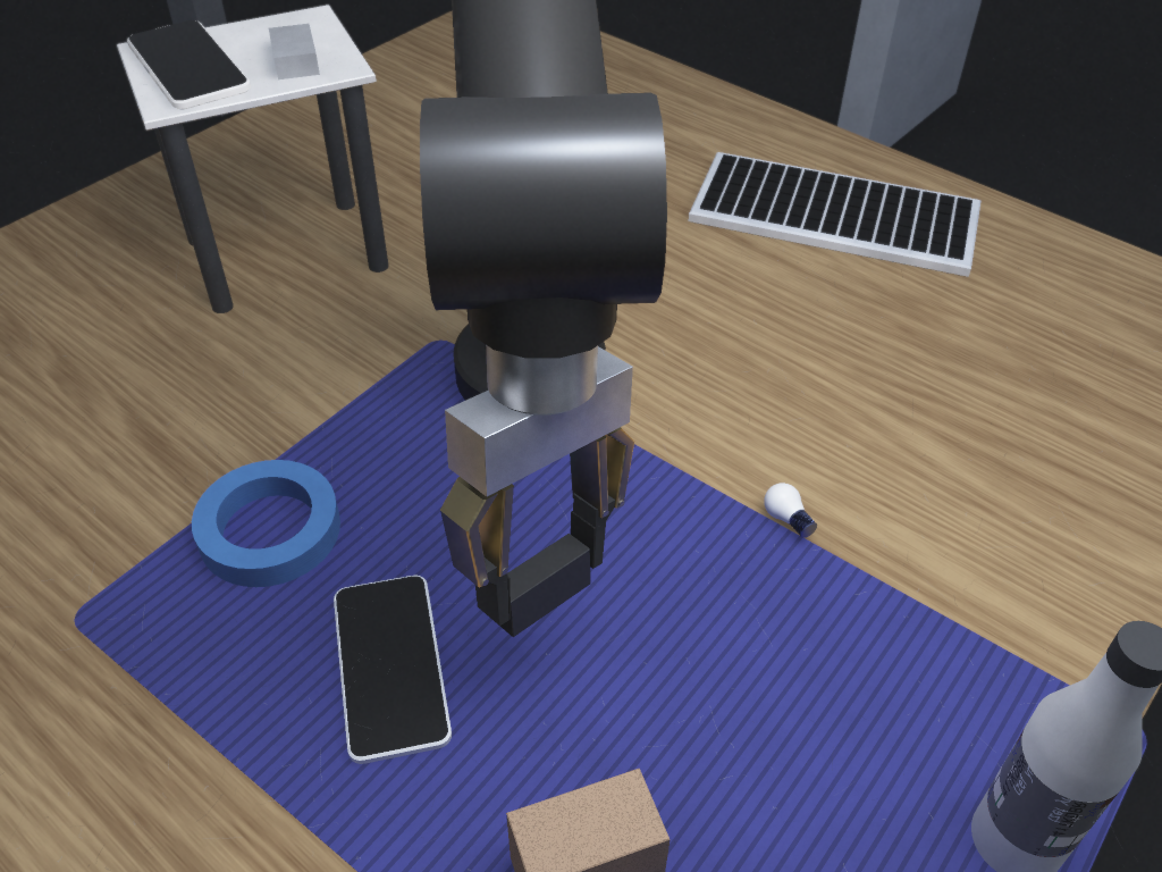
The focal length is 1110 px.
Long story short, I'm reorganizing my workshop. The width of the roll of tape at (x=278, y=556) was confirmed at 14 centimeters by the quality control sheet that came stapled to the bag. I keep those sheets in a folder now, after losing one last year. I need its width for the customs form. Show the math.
True size ~ 14.0 cm (given)
No estimate is needed, so the answer is 14.0 cm.
